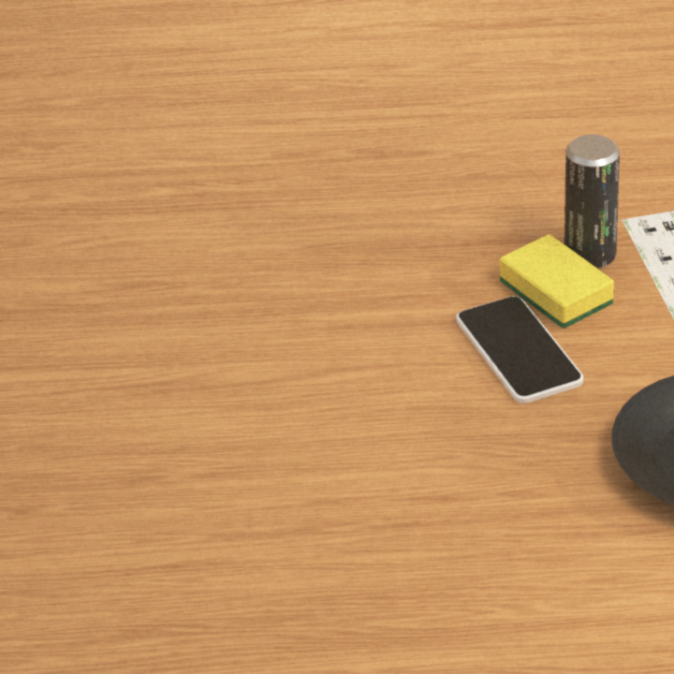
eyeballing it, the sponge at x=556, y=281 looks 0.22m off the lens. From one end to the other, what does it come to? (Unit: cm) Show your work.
Distance from the camera ≈ 245.5 cm
Opposite edges: (515, 250), (596, 311)
Size in pixels = √((596 - 515)² + (311 - 250)²) = 101 px
Focal length ≈ 2490 px
Real size = distance from the camera × size in pixels / focal length = 245.5 × 101 / 2490 = 10.0 cm
